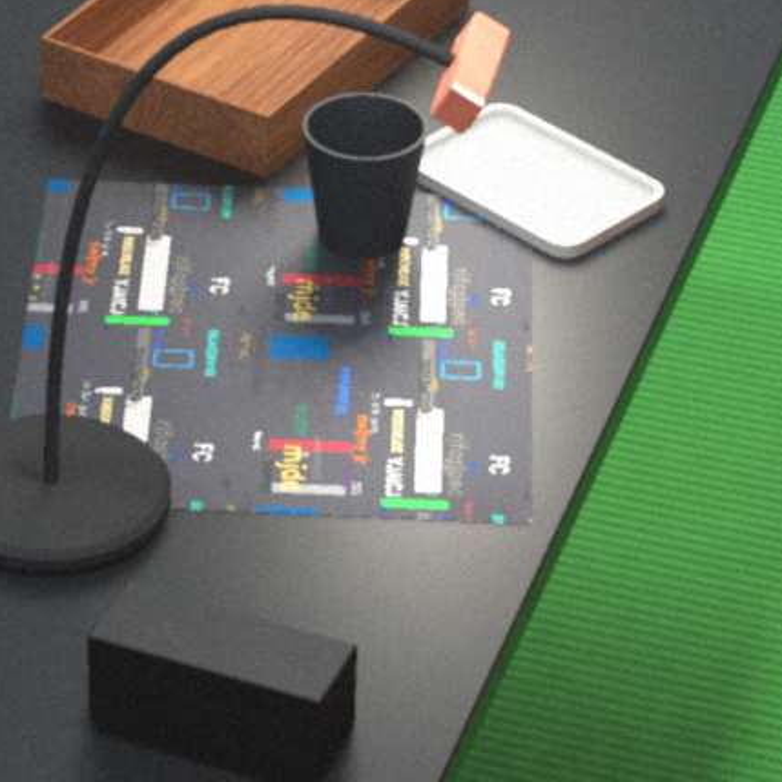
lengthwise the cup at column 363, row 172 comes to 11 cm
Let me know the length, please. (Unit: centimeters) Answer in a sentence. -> You said it's 11cm.
